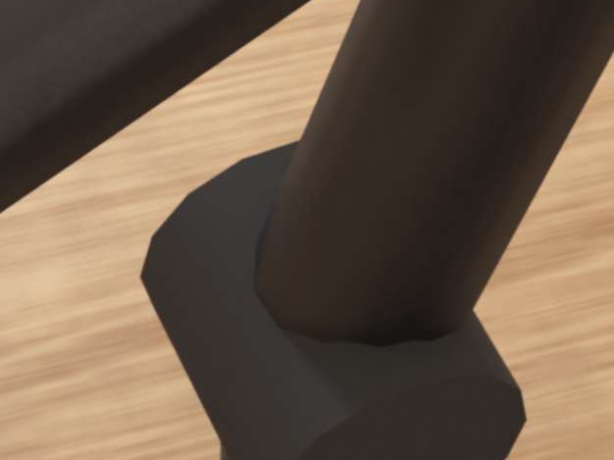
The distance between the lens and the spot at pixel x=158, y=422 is 97.7 cm.
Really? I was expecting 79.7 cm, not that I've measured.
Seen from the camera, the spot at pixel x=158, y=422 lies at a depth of 97.7 cm.
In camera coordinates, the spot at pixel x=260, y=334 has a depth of 72.3 cm.
